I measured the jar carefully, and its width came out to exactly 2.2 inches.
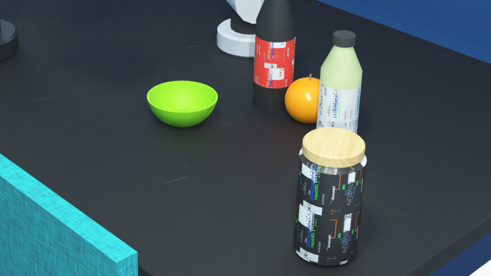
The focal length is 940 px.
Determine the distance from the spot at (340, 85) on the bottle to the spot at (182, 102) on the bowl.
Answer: 8.1 inches
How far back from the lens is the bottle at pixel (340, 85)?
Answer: The camera is 37.6 inches from the bottle at pixel (340, 85).
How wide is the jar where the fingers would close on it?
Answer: 2.2 inches wide.
